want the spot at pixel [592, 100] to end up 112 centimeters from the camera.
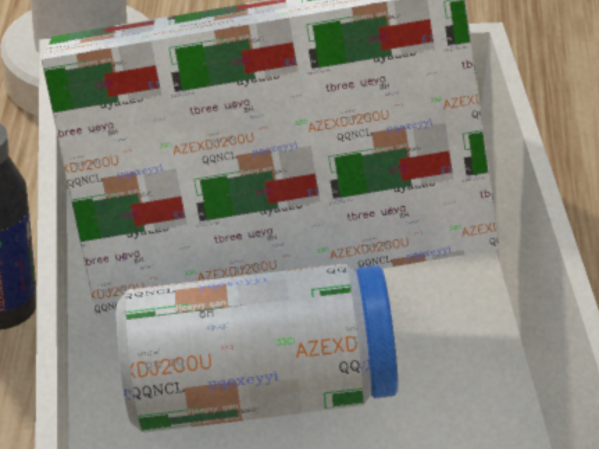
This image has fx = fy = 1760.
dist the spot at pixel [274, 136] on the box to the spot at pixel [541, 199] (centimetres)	16
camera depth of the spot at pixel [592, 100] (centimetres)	128
